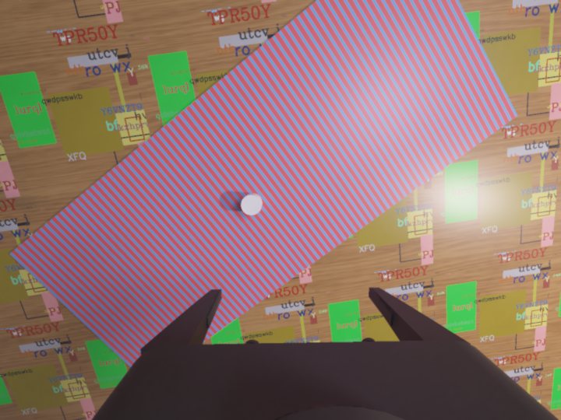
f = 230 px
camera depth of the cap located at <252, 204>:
0.262 meters.
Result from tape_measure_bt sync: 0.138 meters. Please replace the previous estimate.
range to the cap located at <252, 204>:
0.138 meters.
